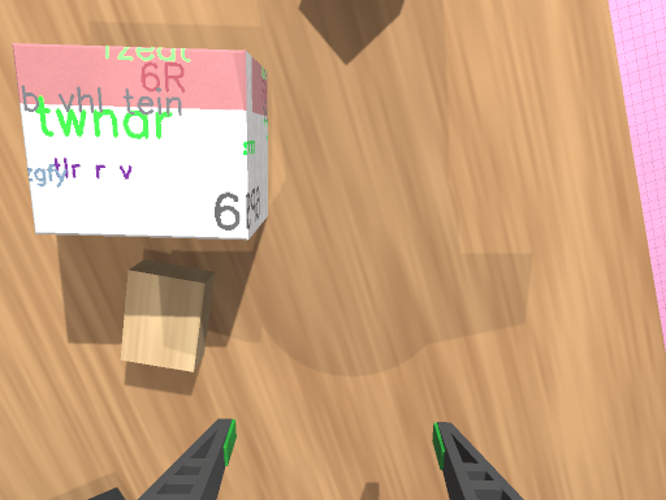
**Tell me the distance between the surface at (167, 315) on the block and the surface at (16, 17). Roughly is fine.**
5 in

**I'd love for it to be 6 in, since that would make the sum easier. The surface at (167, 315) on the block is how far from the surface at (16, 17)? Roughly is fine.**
5 in

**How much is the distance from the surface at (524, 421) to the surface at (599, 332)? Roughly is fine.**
2 in

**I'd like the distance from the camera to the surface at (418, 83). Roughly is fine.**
7 in

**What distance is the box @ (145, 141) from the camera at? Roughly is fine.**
6 in

